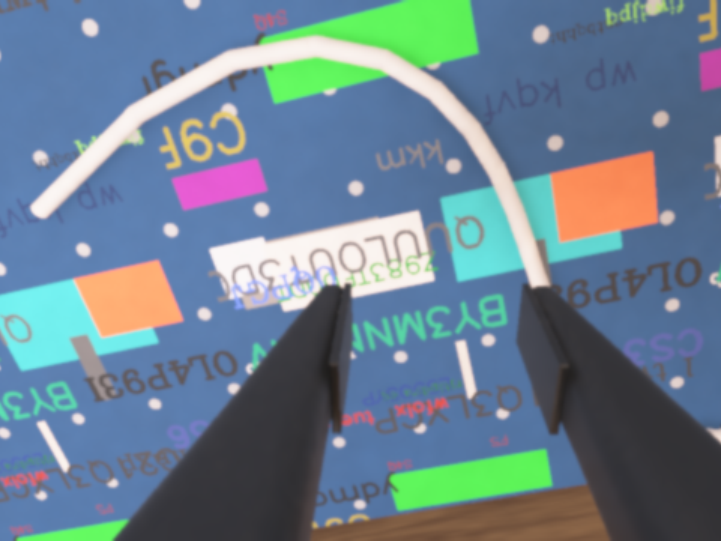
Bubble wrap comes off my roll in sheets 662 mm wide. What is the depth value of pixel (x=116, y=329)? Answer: That's 208 mm.
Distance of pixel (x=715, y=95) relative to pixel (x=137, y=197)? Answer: I'd say 179 mm.
